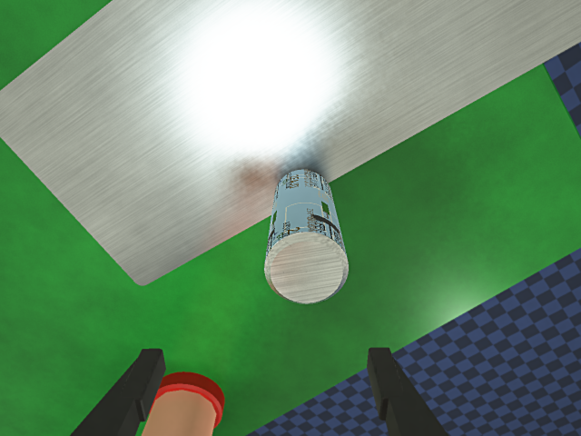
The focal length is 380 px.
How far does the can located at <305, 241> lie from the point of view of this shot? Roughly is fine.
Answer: 22 cm
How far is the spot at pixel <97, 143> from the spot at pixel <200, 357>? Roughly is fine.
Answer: 26 cm
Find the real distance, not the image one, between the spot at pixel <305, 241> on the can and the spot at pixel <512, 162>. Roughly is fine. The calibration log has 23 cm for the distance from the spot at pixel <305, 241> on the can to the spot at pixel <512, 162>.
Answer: 23 cm
